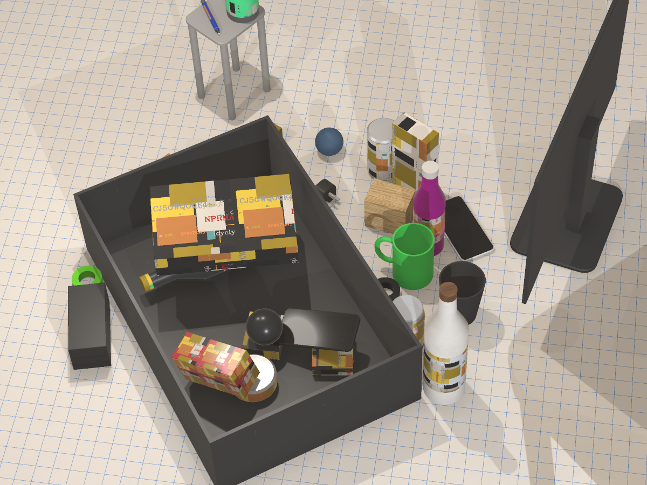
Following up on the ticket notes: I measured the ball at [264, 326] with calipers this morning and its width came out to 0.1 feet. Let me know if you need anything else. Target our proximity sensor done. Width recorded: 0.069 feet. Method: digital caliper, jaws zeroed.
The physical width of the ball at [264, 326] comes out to 0.1 feet.
